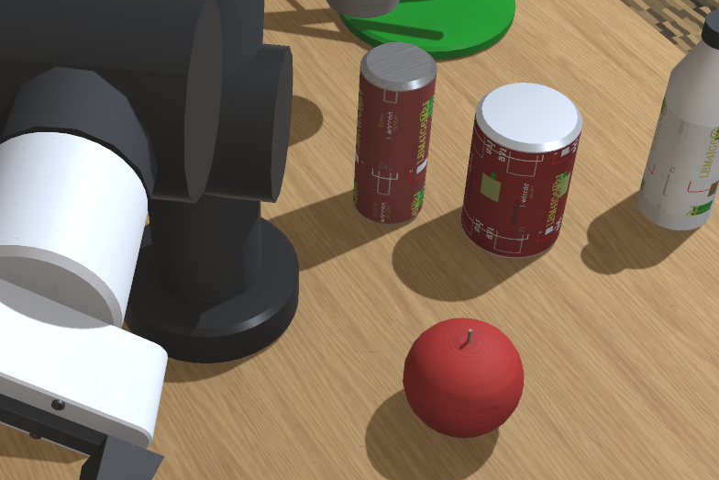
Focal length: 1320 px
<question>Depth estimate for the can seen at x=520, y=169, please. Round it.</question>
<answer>90 cm.</answer>
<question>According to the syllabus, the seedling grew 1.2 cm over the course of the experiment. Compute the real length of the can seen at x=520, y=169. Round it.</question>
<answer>12 cm.</answer>
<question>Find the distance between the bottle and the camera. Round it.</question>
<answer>92 cm.</answer>
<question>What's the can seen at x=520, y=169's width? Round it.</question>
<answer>7 cm.</answer>
